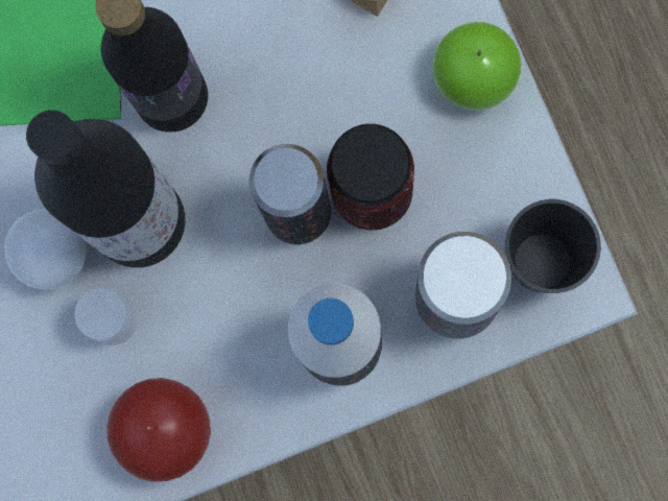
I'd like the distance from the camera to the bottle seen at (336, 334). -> 96.2 cm
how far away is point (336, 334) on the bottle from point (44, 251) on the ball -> 27 cm
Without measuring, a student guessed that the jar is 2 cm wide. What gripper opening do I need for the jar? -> 6.4 cm
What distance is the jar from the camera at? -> 105.9 cm
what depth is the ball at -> 110.9 cm
